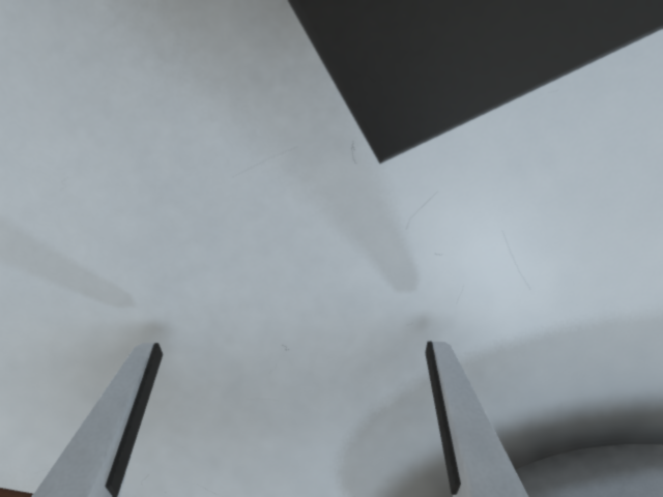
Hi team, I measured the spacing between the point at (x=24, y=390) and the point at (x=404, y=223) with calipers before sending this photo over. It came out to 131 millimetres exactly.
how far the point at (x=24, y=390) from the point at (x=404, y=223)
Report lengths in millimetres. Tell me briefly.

According to the information above, 131 millimetres.

